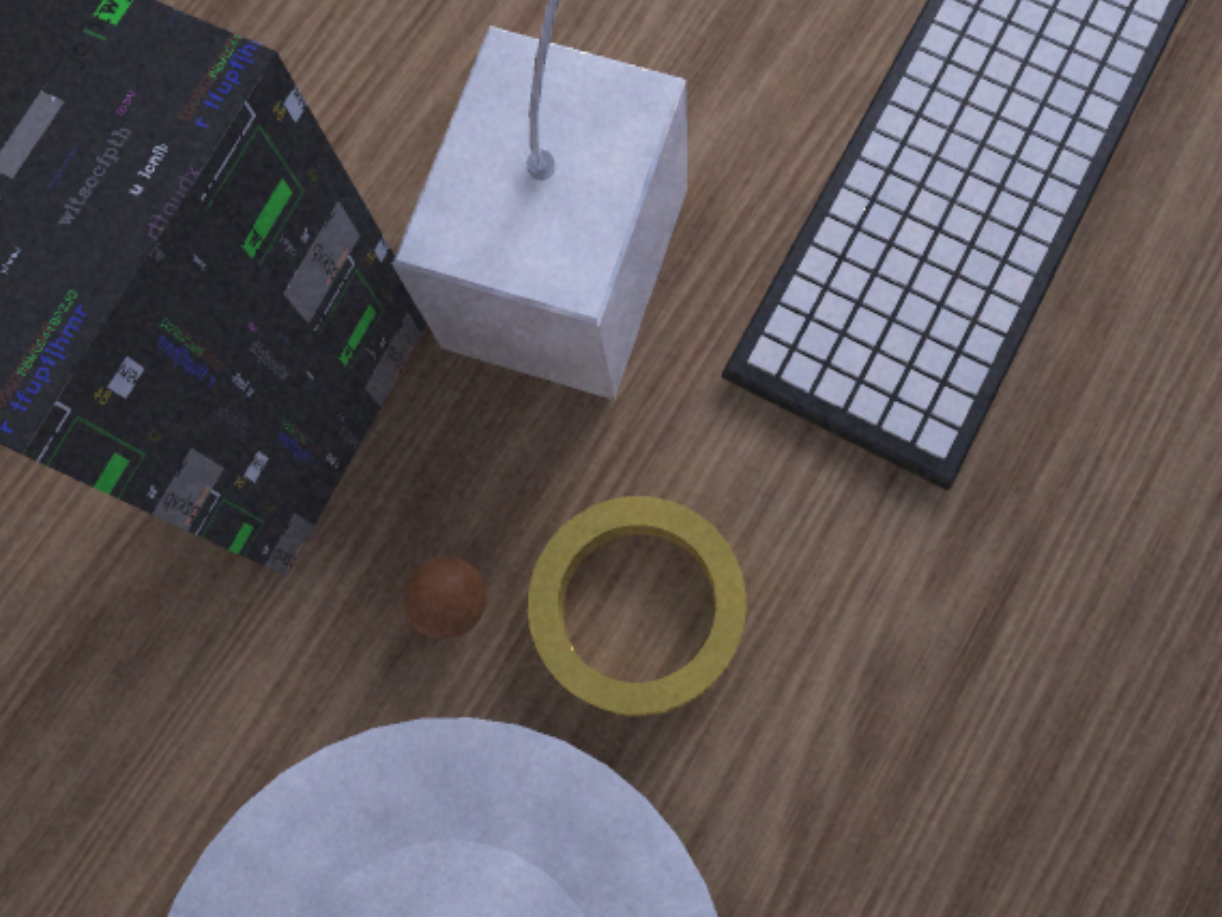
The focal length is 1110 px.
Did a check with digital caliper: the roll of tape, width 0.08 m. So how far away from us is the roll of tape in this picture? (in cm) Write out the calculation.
Physical size ≈ 8.0 cm (as stated)
Edge pixels: (529, 605), (744, 605)
Size in pixels = 744 - 529 = 215 px
Distance from the camera = focal length × physical size / size in pixels = 1110 × 8.0 / 215 = 41.3 cm
